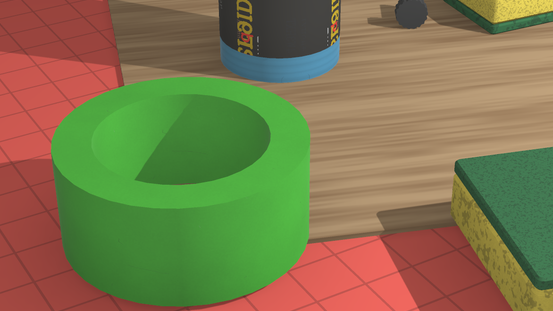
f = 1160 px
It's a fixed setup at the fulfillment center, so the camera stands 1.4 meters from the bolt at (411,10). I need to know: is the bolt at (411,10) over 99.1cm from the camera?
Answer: Yes.
